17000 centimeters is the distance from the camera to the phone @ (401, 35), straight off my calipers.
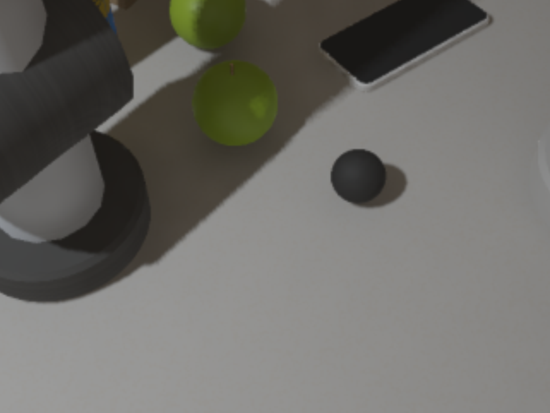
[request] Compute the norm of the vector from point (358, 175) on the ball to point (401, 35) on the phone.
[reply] Somewhere around 18.3 centimeters.
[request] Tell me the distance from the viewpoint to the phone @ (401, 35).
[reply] 17000 centimeters can't be right. It looks like about 70.9 centimeters.
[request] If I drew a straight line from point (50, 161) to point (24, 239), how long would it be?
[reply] About 9.2 centimeters.
